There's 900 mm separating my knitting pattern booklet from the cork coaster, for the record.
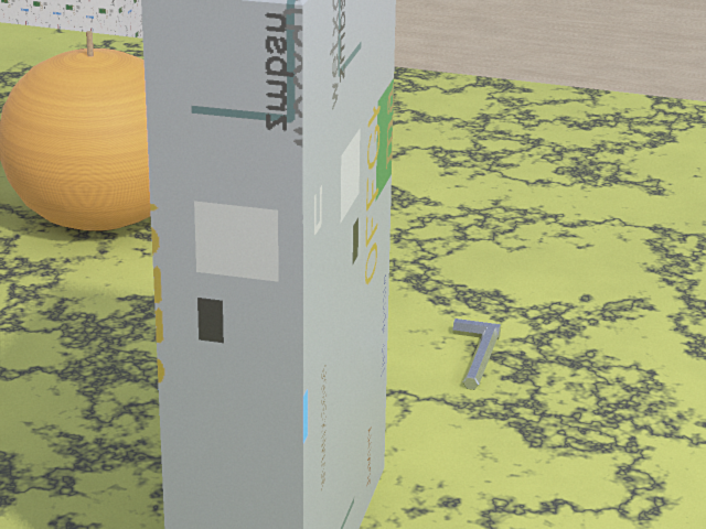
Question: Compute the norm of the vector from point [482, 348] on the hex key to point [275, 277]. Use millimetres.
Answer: 210 mm

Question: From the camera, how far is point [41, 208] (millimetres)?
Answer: 667 mm

